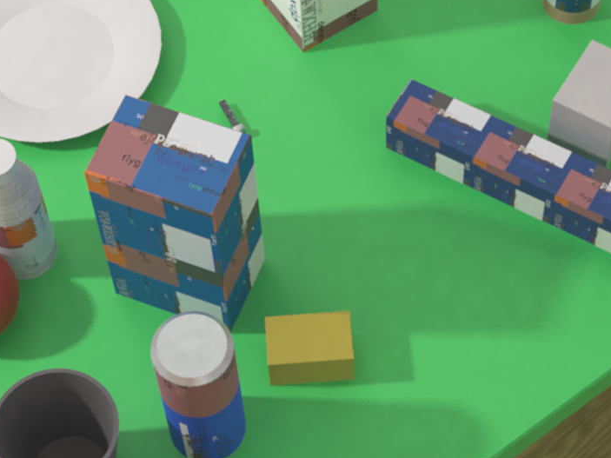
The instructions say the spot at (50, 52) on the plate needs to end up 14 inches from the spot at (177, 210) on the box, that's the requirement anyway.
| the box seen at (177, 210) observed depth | 47.6 inches |
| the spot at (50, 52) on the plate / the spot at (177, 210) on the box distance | 12.1 inches |
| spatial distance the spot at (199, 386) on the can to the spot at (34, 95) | 14.2 inches |
